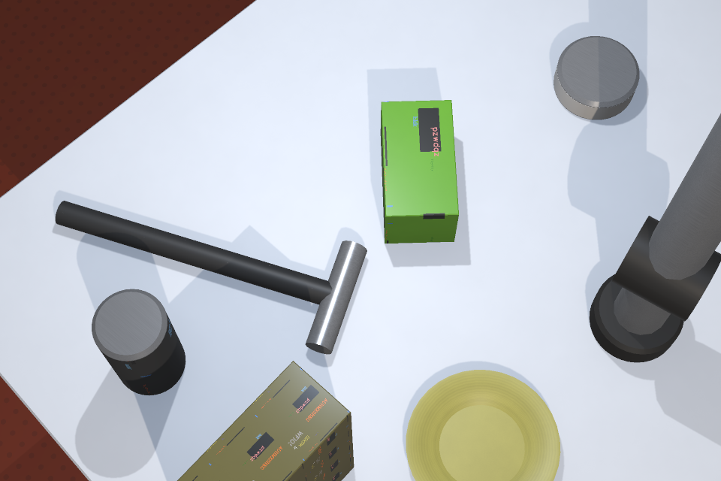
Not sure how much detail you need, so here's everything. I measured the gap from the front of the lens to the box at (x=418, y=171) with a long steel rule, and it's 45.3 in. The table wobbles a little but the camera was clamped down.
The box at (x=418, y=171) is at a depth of 45.3 in.
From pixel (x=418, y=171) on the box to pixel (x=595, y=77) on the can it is 8.9 in.
